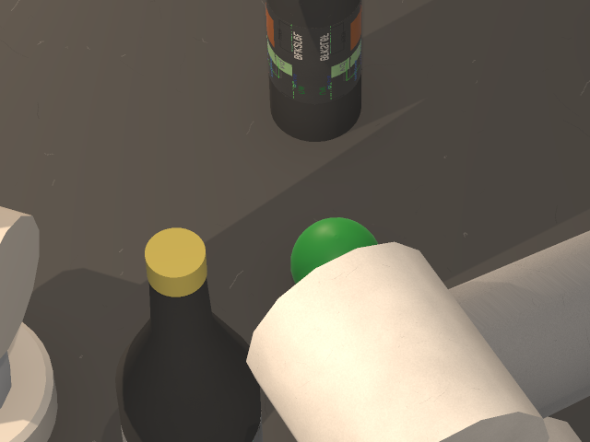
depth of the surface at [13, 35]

1.766 m

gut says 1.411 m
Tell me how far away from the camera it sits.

1.766 m

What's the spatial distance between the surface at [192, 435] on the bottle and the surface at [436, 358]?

0.242 m

